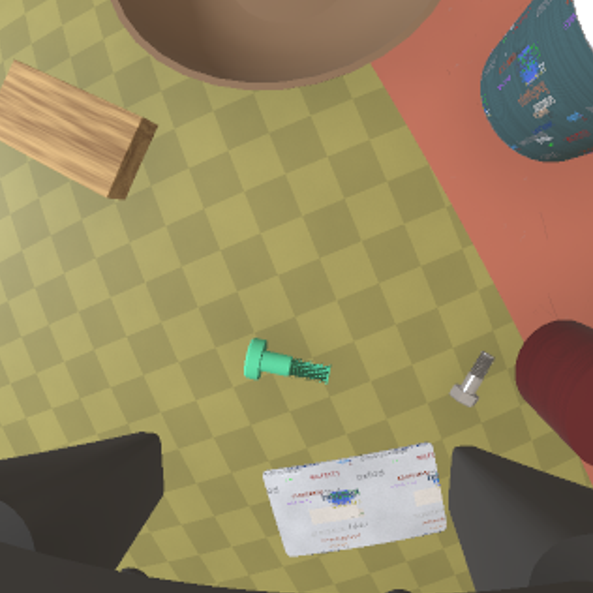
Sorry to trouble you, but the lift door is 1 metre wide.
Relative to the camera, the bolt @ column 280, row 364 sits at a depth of 0.239 metres.
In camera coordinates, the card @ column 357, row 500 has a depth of 0.259 metres.
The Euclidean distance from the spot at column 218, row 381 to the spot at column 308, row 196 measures 0.099 metres.
